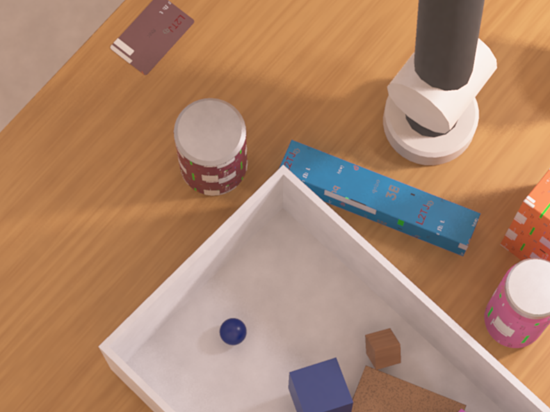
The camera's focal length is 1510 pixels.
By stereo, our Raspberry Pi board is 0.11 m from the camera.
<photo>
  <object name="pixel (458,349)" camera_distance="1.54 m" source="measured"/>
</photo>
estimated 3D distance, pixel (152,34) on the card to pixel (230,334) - 0.37 m
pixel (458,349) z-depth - 1.54 m
